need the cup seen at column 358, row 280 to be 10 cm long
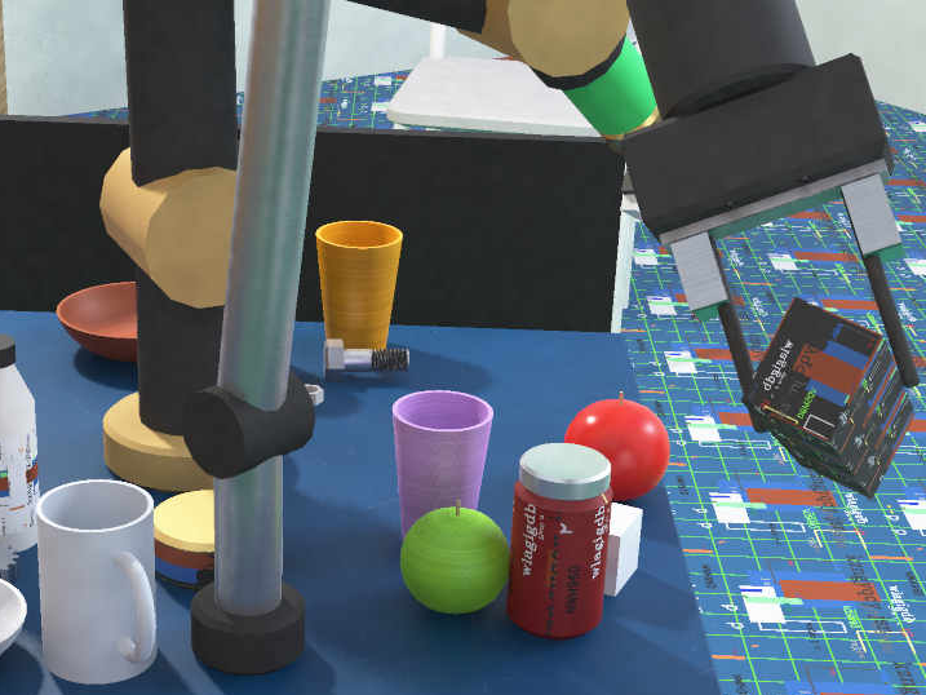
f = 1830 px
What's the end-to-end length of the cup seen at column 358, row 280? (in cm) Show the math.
Distance from the camera ~ 156.7 cm
Edges: (359, 221), (359, 348)
Size in pixels = 348 - 221 = 127 px
Physical size = distance from the camera * size in pixels / focal length = 156.7 * 127 / 1830 = 10.9 cm
